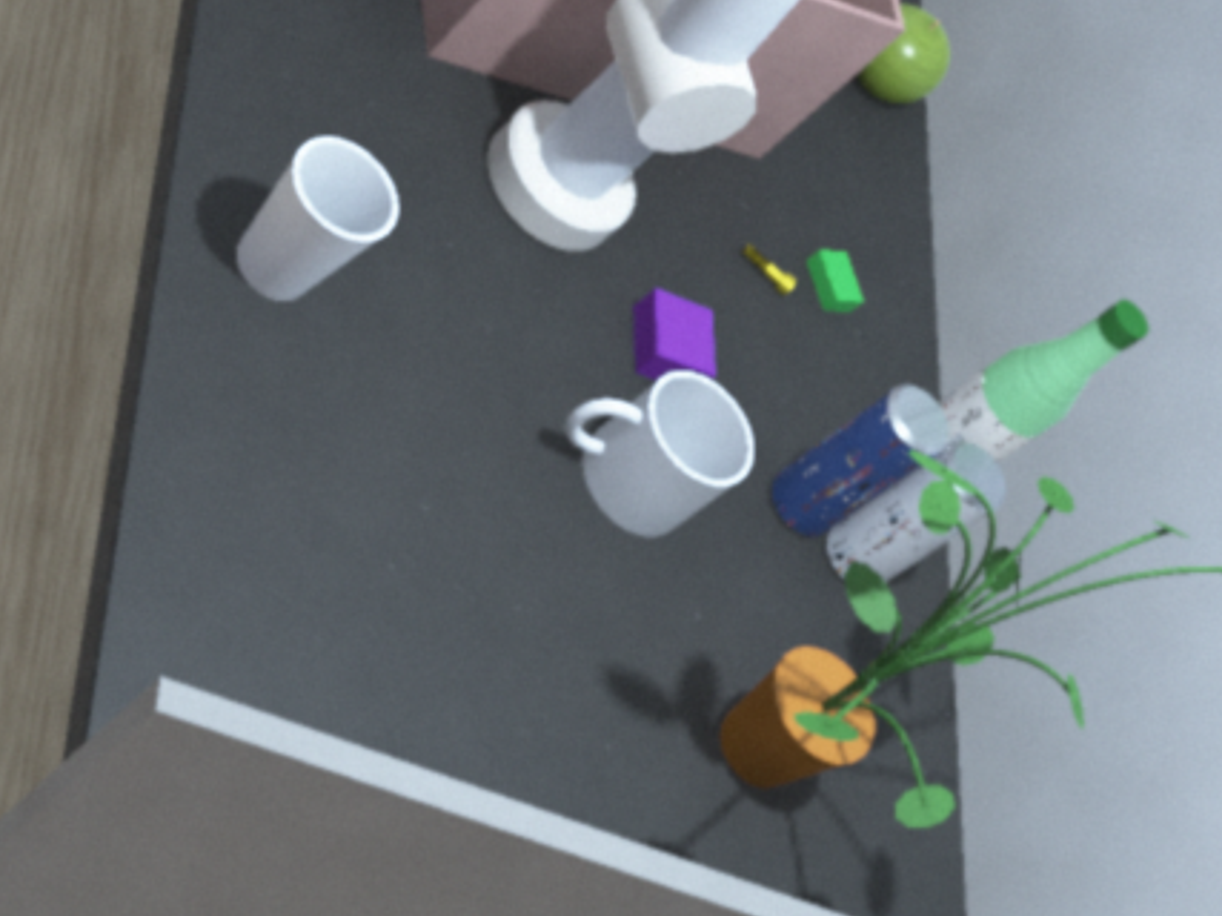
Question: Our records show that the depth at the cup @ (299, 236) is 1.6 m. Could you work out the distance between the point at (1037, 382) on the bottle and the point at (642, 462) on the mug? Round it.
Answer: roughly 0.3 m

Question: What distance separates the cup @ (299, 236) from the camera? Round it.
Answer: 1.6 m

